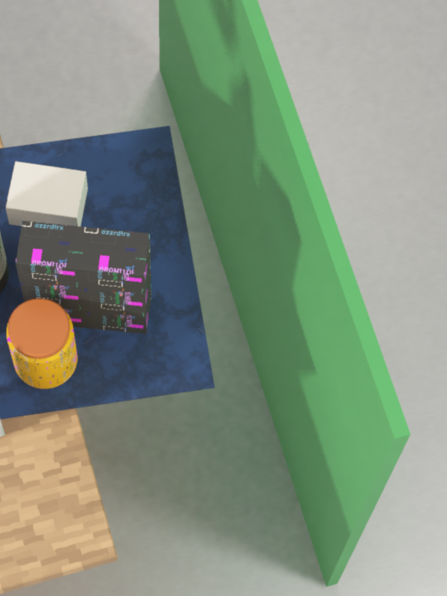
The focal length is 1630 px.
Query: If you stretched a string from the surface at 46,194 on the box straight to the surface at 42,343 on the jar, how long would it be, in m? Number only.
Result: 0.25
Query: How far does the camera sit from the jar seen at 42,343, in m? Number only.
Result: 2.07
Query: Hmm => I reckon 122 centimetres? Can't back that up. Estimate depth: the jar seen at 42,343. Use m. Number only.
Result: 2.07
